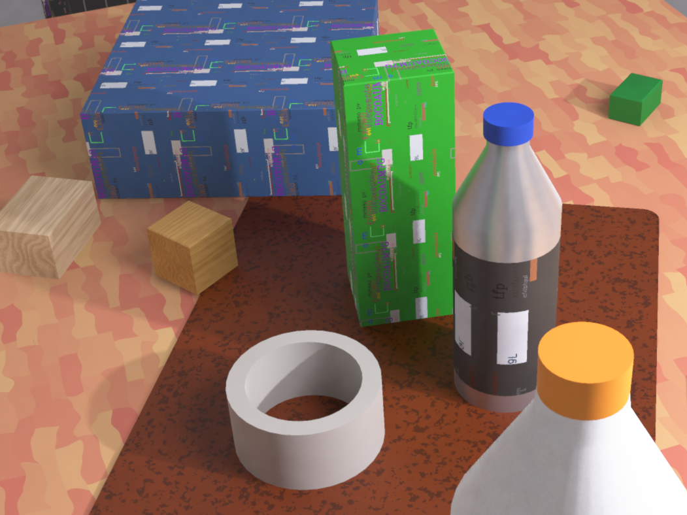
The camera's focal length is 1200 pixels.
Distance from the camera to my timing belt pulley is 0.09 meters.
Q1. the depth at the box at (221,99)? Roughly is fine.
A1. 1.01 meters

